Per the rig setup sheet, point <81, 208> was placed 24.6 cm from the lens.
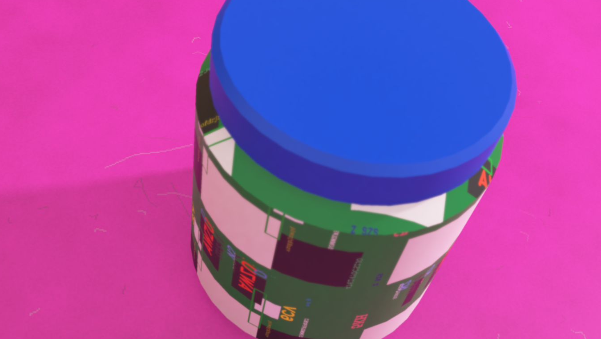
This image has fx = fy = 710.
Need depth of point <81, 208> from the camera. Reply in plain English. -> That's 24.6 cm.
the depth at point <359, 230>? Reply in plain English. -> The camera is 16.4 cm from point <359, 230>.
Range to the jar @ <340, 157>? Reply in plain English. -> That's 15.2 cm.
